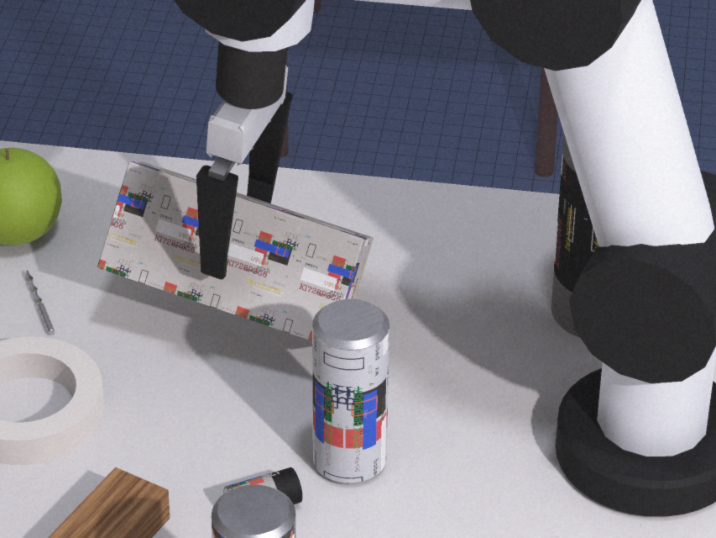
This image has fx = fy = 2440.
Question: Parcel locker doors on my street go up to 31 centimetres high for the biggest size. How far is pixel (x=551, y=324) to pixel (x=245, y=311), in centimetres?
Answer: around 24 cm

